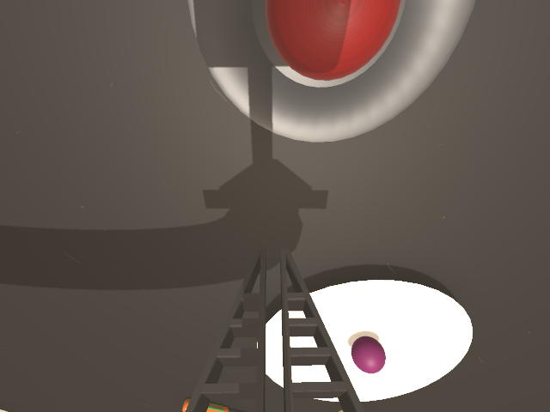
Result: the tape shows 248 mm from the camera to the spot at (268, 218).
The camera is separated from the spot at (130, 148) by 215 mm.
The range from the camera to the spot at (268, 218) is 248 mm.
